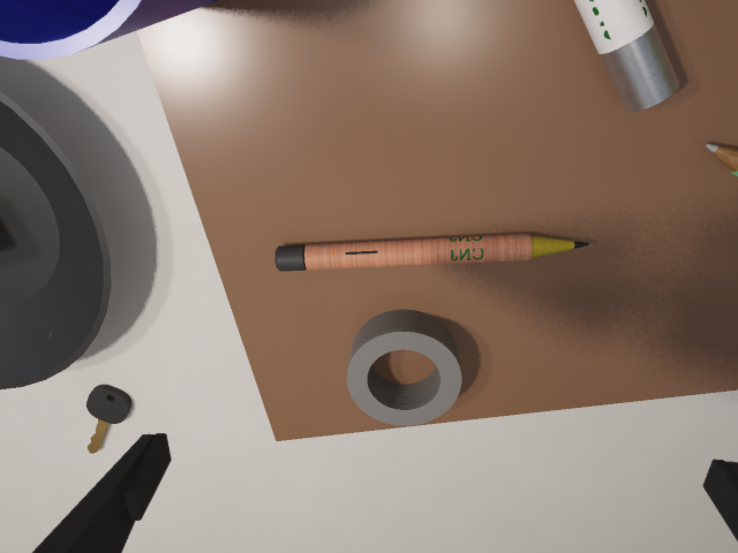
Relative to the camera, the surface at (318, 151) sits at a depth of 218 mm.
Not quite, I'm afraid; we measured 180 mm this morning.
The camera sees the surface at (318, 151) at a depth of 180 mm.
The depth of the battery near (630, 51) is 149 mm.
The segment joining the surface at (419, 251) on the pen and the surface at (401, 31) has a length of 68 mm.
